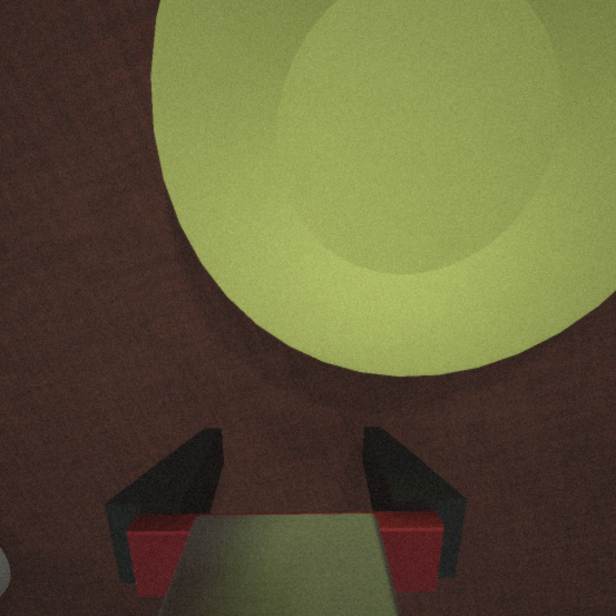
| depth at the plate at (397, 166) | 4.1 in. |
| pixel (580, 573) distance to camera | 6.3 in. |
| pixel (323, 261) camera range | 4.5 in. |
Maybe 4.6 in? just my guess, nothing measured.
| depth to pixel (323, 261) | 4.5 in. |
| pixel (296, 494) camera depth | 6.2 in. |
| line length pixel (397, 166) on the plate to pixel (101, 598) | 11.6 in. |
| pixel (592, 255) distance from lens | 3.9 in. |
